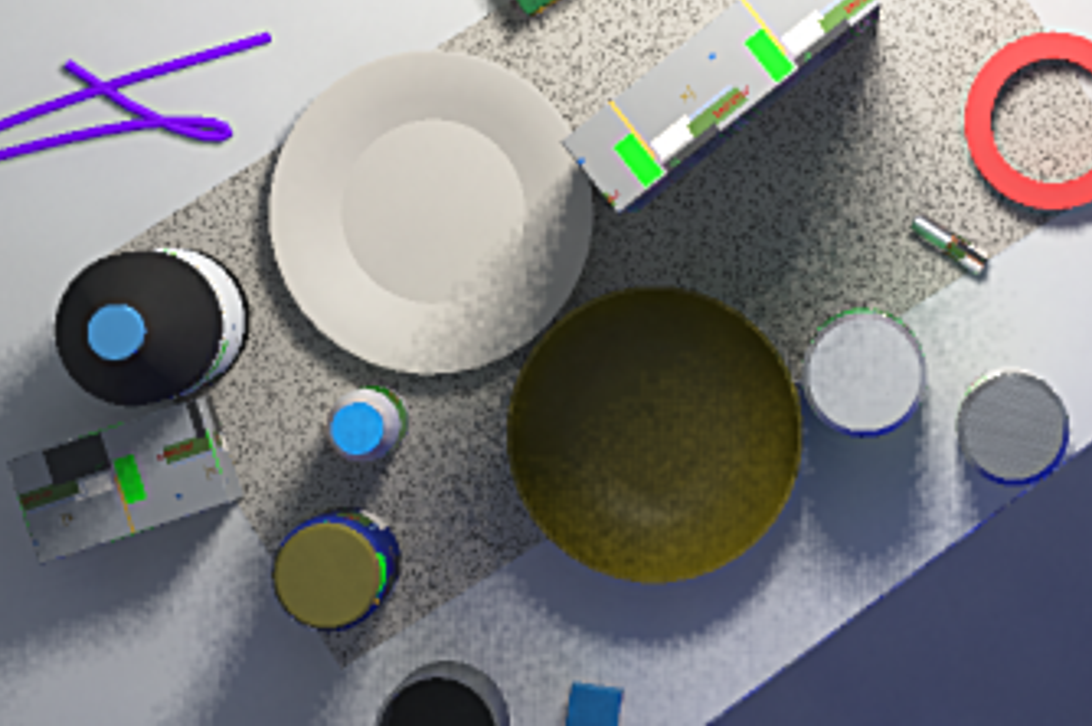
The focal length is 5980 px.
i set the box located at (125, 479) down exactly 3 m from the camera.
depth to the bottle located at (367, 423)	2.96 m
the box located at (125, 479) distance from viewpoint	3 m
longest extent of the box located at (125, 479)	0.11 m
